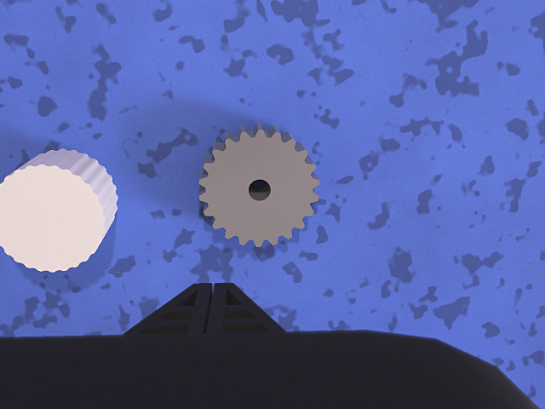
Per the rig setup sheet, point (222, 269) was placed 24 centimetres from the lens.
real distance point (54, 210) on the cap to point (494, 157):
16.8 centimetres
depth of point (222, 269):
24 centimetres
